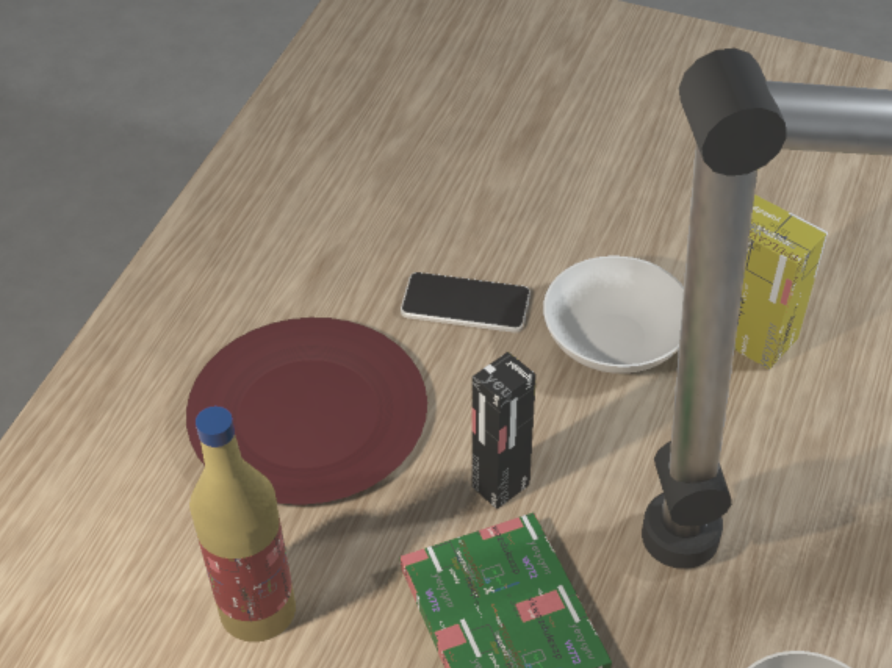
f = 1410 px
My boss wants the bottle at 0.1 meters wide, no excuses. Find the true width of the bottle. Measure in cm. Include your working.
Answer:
Distance: about 125.0 cm
Opposite edges: (197, 533), (278, 513)
Span in the image = sqrt((278 - 197)^2 + (533 - 513)^2) = 83 px
Physical span = distance * span in the image / focal length = 125.0 * 83 / 1410 = 7.4 cm
